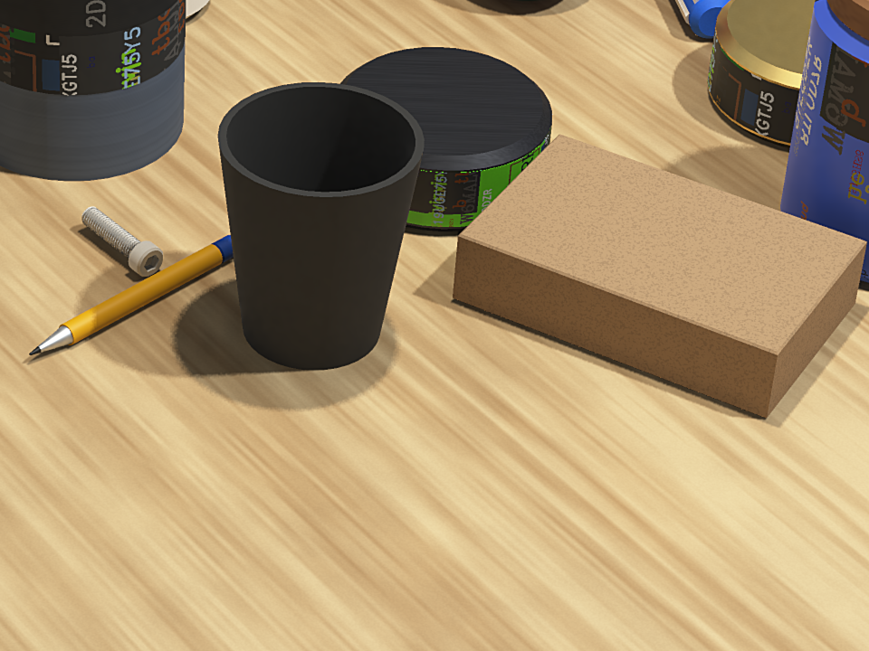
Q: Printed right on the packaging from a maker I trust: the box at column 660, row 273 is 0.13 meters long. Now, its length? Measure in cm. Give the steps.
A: True span = 13.0 cm (your figure)
No estimate is needed, so the answer is 13.0 cm.
